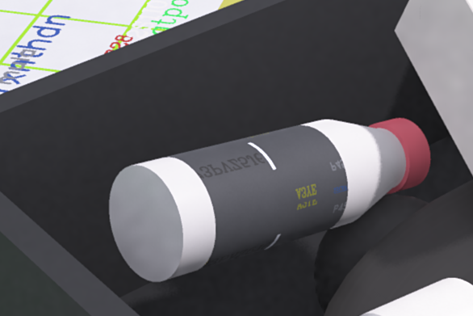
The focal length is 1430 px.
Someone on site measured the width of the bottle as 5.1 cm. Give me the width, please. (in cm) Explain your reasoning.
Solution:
Real span = 5.1 cm (your figure)
No estimate is needed, so the answer is 5.1 cm.
